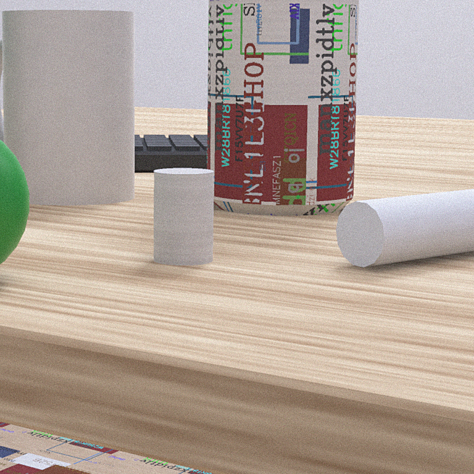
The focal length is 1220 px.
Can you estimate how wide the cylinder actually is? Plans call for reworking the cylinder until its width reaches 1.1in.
It's about 0.9in across.
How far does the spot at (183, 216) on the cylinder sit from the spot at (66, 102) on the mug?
I'd say 7.5in.
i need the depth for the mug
Roughly 25in.
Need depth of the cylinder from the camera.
18.3in from the camera.
